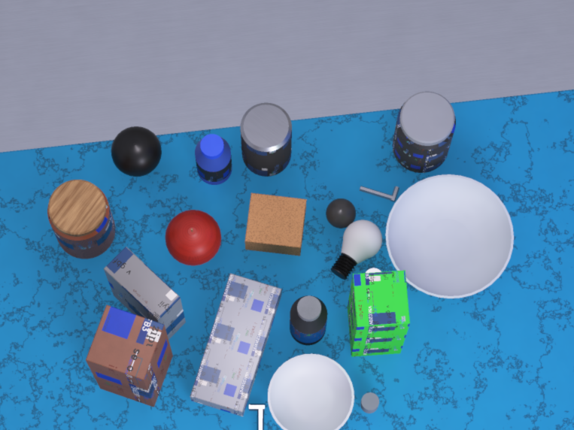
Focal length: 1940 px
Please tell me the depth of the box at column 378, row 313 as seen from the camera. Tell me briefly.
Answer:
2.35 m.
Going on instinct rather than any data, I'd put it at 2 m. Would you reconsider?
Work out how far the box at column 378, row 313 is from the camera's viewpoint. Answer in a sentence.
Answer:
The depth is 2.35 m.
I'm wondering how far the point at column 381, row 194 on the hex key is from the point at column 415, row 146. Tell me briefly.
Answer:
Around 0.12 m.
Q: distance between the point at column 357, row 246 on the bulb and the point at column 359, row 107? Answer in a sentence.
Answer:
My estimate is 0.88 m.
